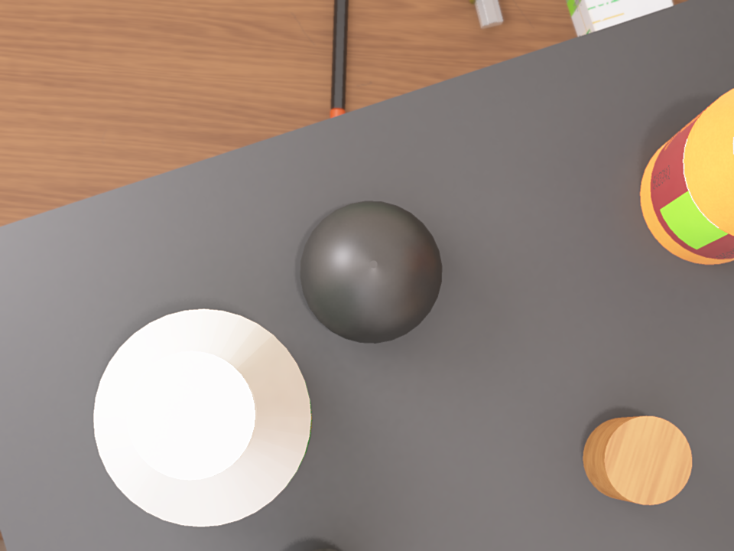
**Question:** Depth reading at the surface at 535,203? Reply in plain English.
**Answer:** That's 49.2 centimeters.

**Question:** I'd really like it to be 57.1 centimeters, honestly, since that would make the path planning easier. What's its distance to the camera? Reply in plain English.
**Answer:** About 49.2 centimeters.

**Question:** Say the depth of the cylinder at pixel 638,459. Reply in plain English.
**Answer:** 44.8 centimeters, roughly.

